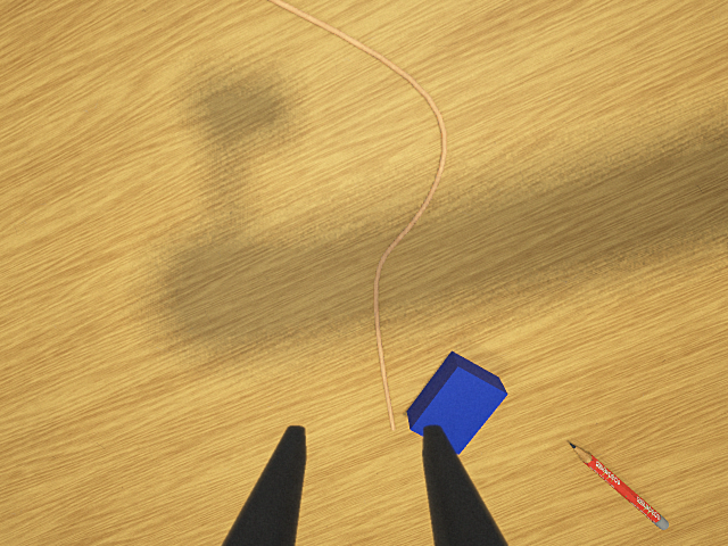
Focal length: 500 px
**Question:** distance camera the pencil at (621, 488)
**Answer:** 38.5 cm

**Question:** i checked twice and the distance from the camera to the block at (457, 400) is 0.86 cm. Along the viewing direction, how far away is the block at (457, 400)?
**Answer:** That 0.86 cm doesn't fit this picture. I'd estimate 33.9 cm.

